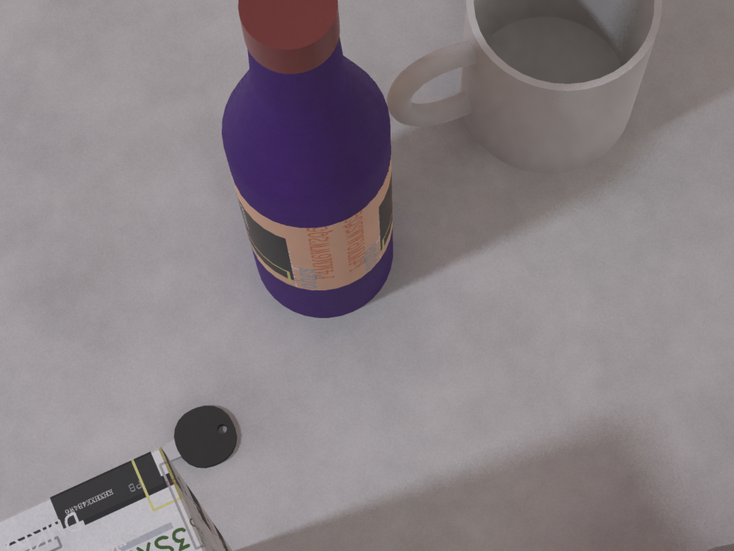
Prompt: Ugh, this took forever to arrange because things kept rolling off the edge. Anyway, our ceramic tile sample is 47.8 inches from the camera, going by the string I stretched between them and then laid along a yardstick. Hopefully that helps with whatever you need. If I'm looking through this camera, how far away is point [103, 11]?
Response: 29.3 inches

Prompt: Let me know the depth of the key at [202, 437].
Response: 26.7 inches

